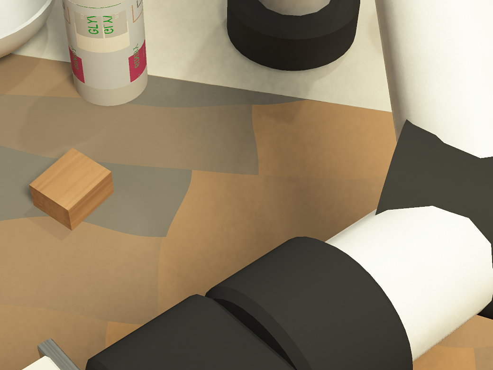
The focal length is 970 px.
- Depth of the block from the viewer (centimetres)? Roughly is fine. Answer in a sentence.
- I'd say 56 cm.
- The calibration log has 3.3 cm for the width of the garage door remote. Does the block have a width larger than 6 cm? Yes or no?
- no
